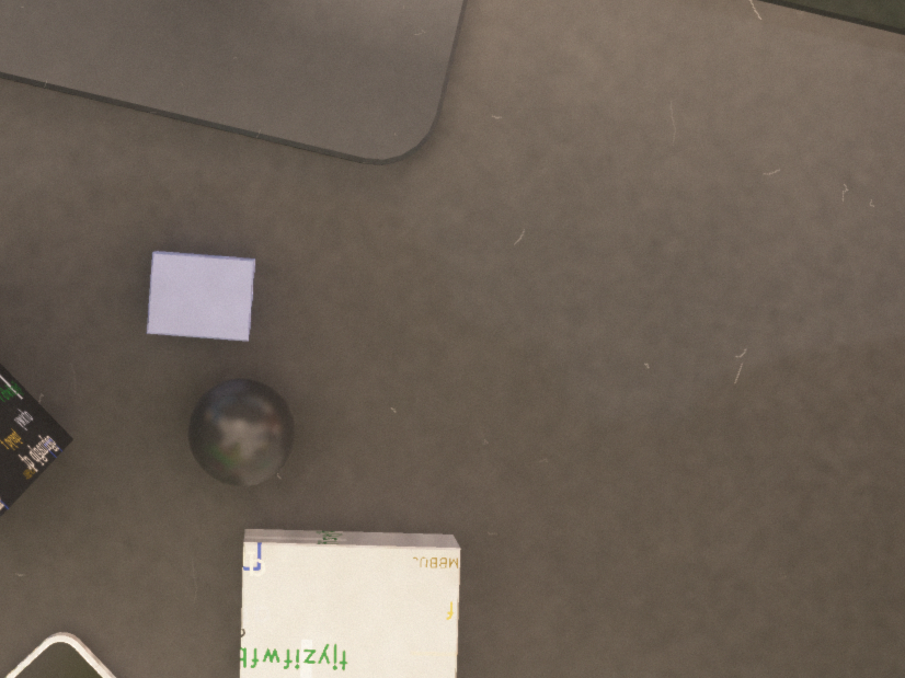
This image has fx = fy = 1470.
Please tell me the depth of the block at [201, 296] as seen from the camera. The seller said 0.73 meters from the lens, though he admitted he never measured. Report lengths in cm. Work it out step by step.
Actual size: about 4.0 cm
Edges: (150, 292), (251, 299)
Size in pixels = sqrt((251 - 150)^2 + (299 - 292)^2) = 101 px
Depth = focal length * actual size / size in pixels = 1470 * 4.0 / 101 = 58.2 cm
